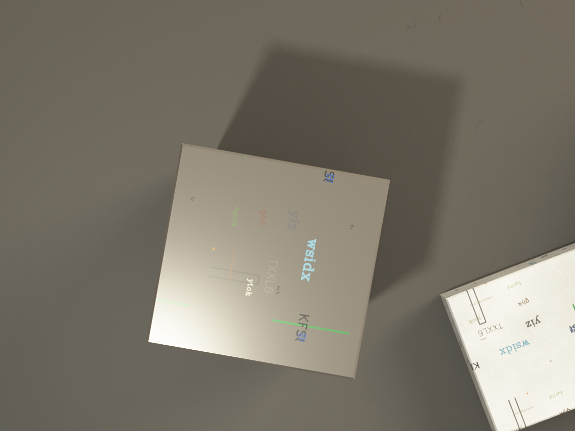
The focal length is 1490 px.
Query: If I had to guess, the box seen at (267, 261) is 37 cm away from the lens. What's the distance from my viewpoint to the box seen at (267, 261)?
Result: The box seen at (267, 261) sits 51 cm from the camera.
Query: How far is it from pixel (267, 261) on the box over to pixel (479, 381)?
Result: A straight line from pixel (267, 261) on the box to pixel (479, 381) would be 21.7 cm long.
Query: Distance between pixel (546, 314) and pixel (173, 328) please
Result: A string stretched from pixel (546, 314) to pixel (173, 328) would measure 24.3 cm.
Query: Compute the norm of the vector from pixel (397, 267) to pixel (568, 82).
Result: Measured in 3D, the distance from pixel (397, 267) to pixel (568, 82) is 12.2 cm.
